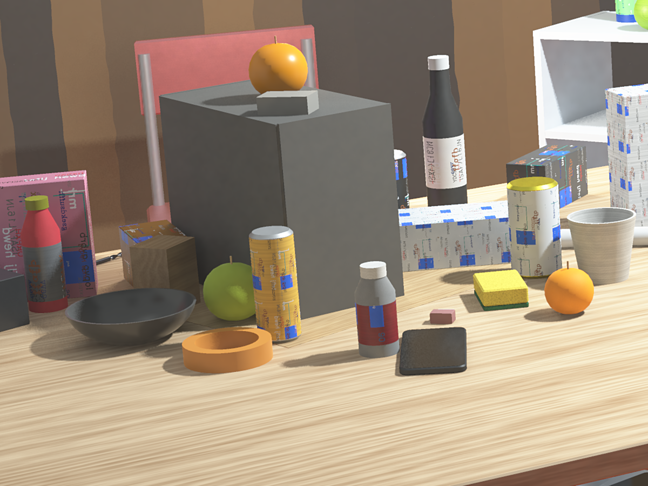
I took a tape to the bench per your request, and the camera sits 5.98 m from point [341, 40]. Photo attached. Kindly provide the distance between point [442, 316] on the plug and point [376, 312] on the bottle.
Approximately 0.16 m.
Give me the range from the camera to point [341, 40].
5.98 m.
